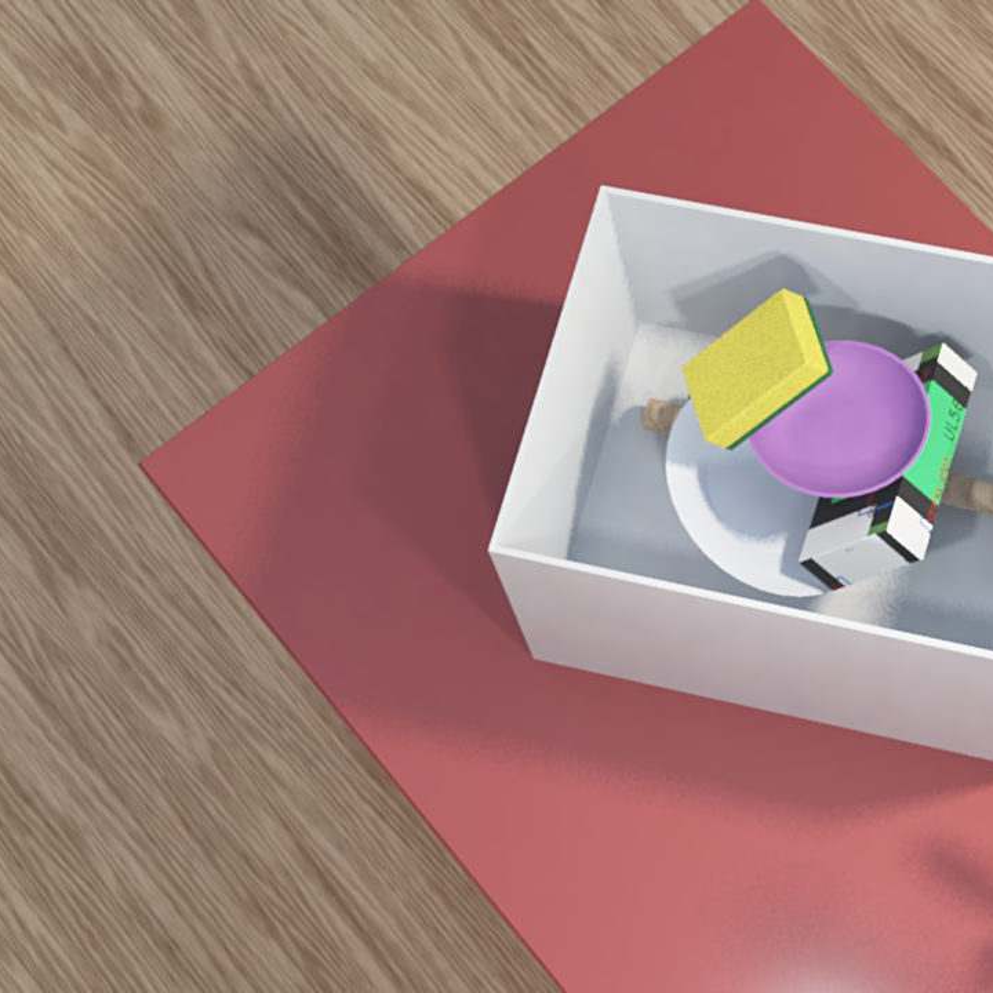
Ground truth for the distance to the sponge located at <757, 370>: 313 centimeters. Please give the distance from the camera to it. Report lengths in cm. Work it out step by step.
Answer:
Distance ≈ 313.0 cm (given)
There's nothing to calculate: the depth is 313.0 cm.
